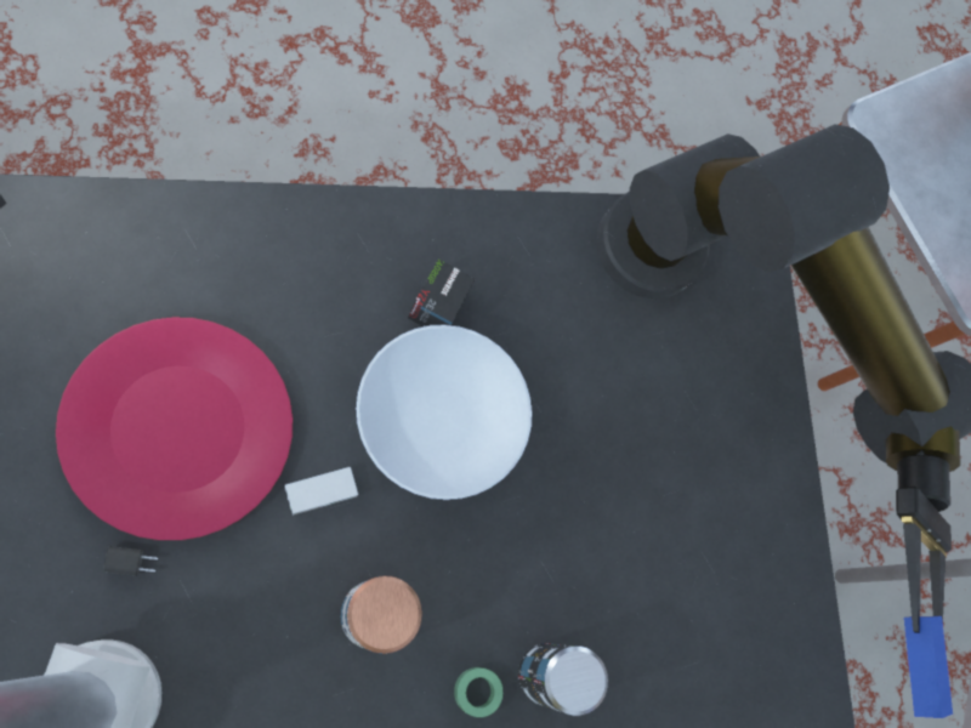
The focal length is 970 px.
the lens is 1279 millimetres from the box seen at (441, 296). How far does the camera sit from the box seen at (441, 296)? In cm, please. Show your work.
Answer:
Distance = 127.9 cm (given)
No estimate is needed, so the answer is 127.9 cm.
